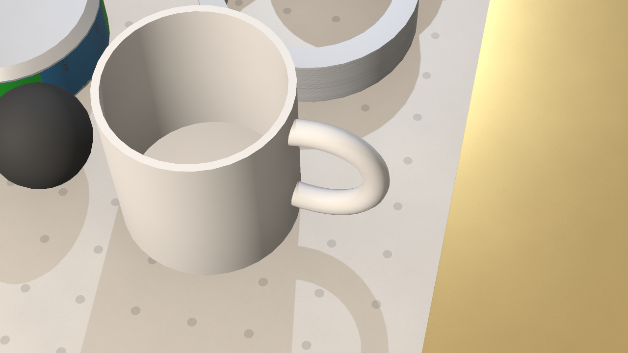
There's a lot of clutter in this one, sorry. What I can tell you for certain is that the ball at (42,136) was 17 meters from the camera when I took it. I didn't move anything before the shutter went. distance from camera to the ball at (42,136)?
Roughly 0.464 meters. The 17 meters figure must have the wrong number or unit.
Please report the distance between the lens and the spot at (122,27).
0.541 meters
